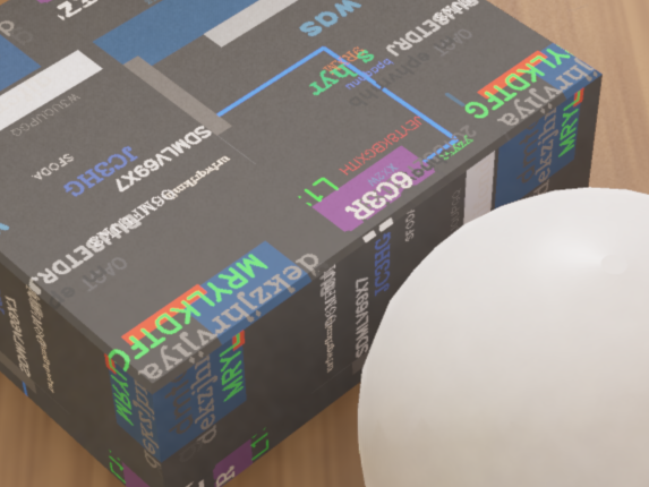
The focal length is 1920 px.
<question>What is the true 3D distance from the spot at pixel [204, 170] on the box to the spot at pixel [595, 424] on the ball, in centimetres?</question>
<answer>7.8 cm</answer>
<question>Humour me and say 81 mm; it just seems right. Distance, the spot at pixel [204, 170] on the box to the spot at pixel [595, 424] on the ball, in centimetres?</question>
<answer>7.8 cm</answer>
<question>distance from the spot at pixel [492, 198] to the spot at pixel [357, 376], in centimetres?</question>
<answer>3.1 cm</answer>
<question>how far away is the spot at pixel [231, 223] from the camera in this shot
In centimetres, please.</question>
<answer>25.4 cm</answer>
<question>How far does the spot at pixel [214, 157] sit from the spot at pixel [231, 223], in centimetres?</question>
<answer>1.3 cm</answer>
